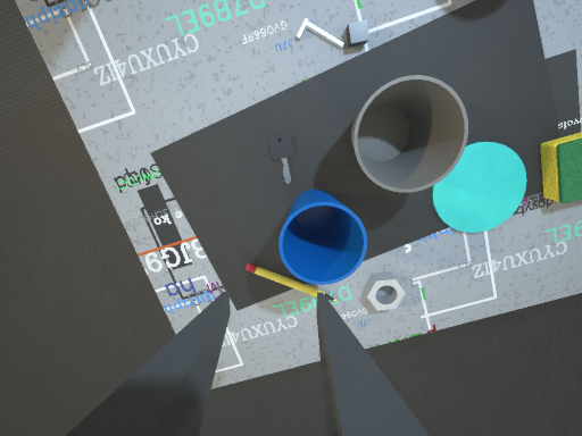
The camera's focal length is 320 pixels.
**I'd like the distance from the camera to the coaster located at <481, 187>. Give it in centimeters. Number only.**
35.3

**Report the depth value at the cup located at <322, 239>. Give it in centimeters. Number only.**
34.5

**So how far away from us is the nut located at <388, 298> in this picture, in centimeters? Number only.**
38.8

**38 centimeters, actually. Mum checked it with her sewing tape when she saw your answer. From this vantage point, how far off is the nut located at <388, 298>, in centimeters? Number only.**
38

